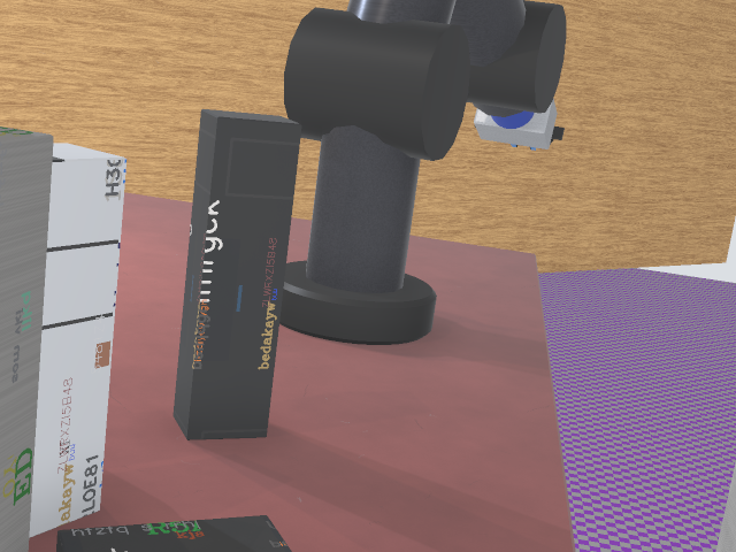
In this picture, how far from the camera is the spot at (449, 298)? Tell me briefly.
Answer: The spot at (449, 298) is at a depth of 101.4 cm.
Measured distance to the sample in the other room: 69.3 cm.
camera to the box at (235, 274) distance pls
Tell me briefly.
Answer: The box at (235, 274) is at a depth of 59.1 cm.
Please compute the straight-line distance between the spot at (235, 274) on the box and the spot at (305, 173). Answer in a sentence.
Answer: Going straight from the spot at (235, 274) on the box to the spot at (305, 173) covers 308.1 cm.
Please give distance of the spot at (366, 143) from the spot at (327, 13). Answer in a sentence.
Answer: The 3D distance between the spot at (366, 143) and the spot at (327, 13) comes to 10.9 cm.
